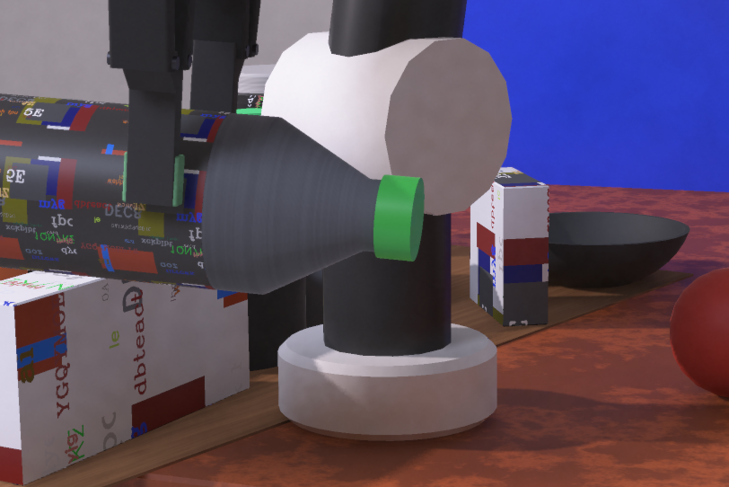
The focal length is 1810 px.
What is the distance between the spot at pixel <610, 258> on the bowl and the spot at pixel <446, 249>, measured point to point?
28.9 centimetres
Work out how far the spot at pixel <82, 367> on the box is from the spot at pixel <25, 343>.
4.2 centimetres
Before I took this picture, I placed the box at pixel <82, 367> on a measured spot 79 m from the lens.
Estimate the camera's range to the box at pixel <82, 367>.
That 79 m doesn't fit this picture. I'd estimate 78.6 centimetres.
